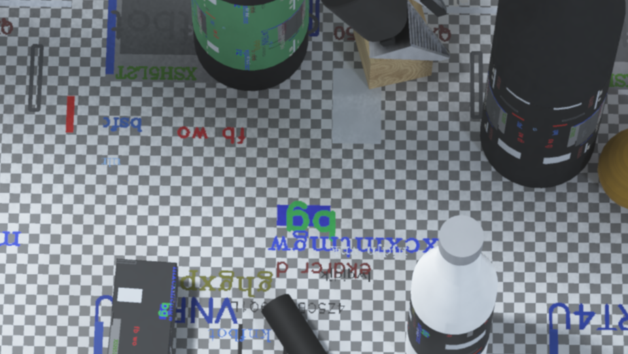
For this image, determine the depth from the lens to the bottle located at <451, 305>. 2.21 m
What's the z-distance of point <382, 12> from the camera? 2.01 m
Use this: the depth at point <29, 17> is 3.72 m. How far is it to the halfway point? 1.86 m
